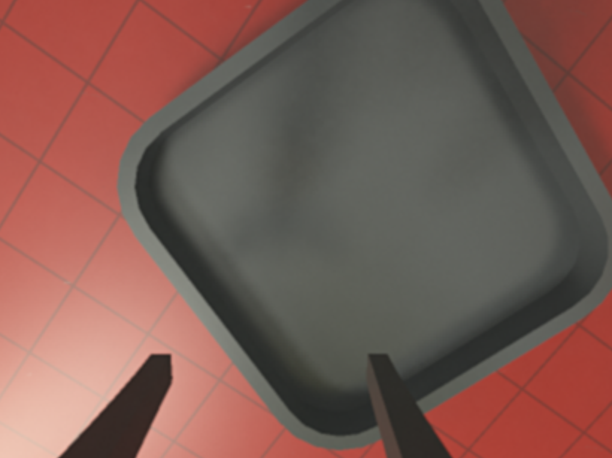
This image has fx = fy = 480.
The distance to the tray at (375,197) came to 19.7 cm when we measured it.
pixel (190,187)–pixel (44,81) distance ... 6.9 cm.
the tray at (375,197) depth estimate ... 19.7 cm.
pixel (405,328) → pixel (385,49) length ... 11.4 cm.
